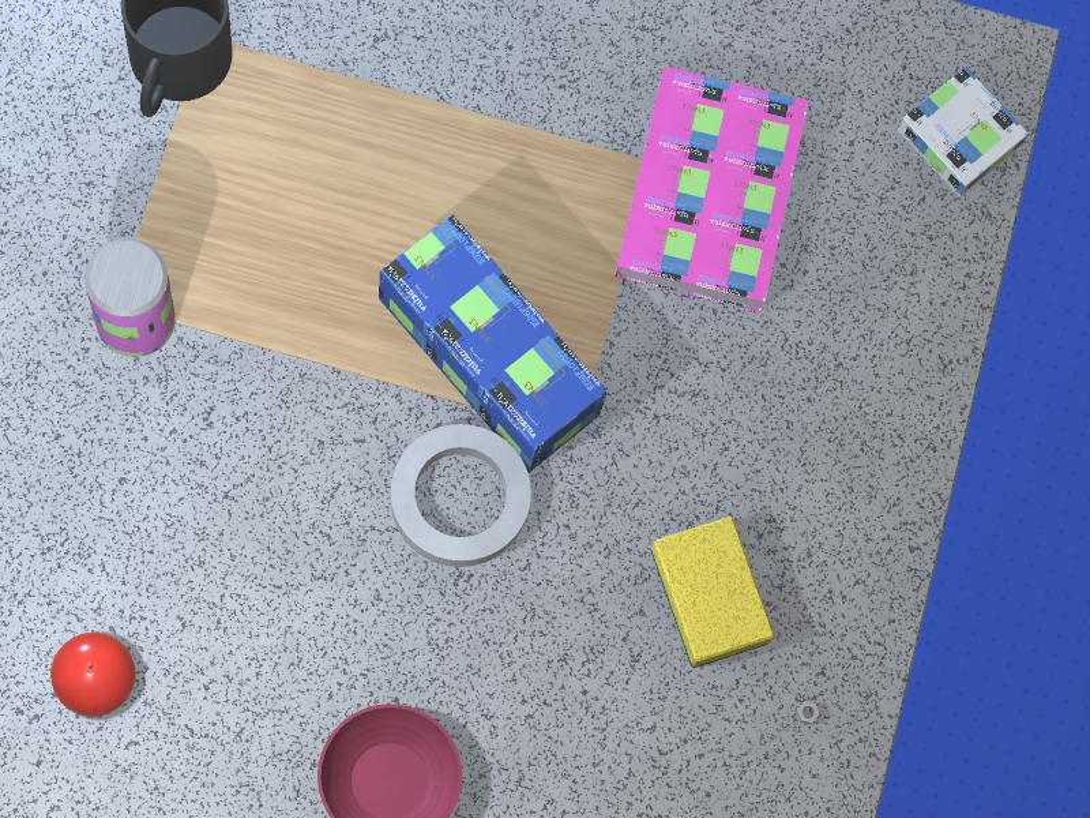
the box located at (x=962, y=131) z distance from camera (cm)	256
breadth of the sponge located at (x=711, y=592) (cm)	7
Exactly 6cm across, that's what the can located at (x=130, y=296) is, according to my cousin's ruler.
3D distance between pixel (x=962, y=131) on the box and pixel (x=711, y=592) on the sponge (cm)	44
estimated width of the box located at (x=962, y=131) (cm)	8
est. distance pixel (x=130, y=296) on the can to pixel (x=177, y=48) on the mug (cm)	27
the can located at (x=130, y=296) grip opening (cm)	6
